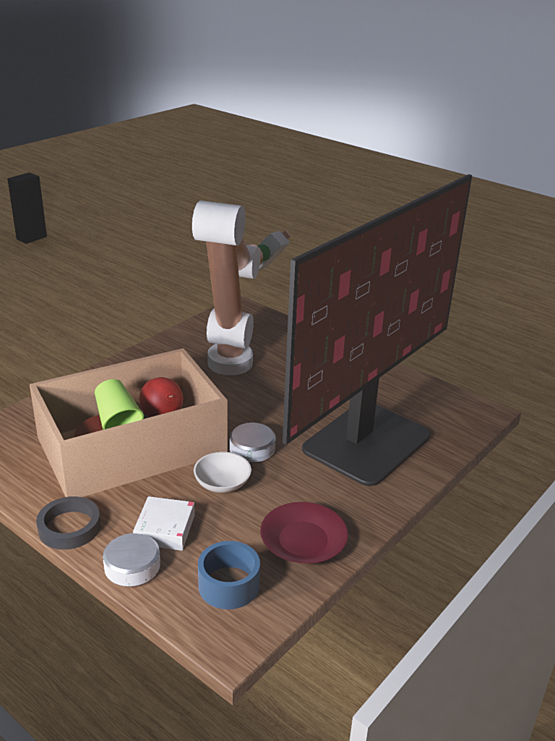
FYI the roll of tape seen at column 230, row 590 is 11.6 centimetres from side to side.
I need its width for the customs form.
11.6 centimetres
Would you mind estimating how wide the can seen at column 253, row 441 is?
10.7 centimetres
